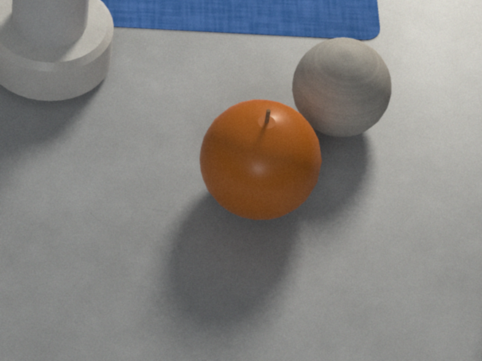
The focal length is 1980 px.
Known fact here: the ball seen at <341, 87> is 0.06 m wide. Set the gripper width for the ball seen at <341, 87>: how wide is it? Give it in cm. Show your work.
Physical size = 6.0 cm (as stated)
No estimate is needed, so the answer is 6.0 cm.
